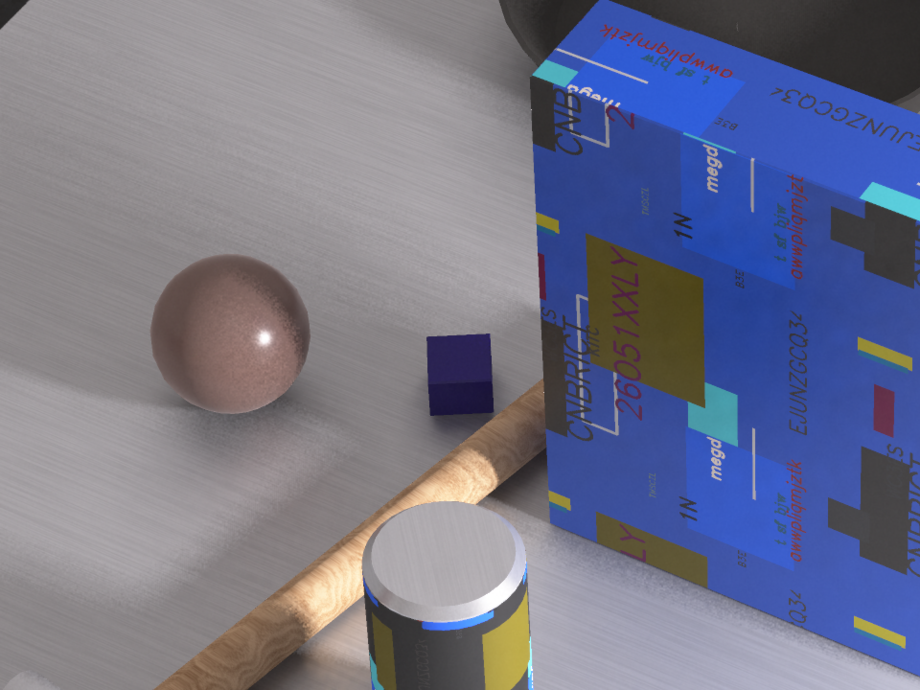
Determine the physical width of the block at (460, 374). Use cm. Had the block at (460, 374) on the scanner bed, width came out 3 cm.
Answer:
3cm wide.
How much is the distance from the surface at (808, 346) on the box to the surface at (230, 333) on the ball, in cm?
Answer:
I get 32cm.
